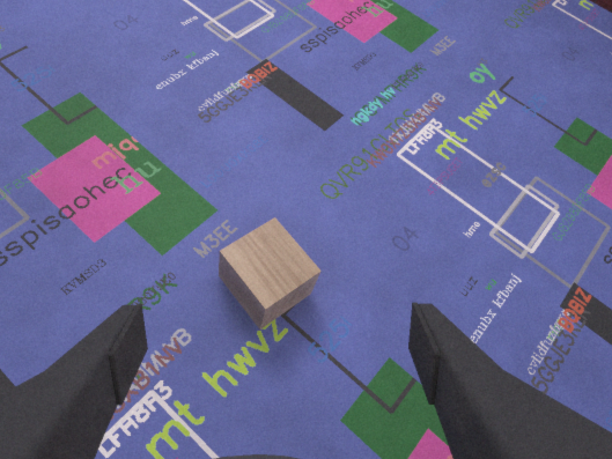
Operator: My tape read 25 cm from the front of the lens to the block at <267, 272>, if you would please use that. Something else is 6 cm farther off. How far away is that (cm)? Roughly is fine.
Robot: 31
